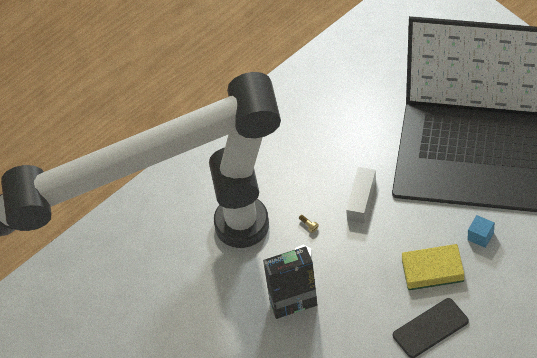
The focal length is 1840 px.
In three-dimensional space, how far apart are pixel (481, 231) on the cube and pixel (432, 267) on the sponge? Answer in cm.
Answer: 12 centimeters
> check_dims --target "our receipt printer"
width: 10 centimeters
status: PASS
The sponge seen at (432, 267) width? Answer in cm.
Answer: 8 centimeters
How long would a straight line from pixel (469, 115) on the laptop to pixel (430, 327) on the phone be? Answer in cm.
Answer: 51 centimeters
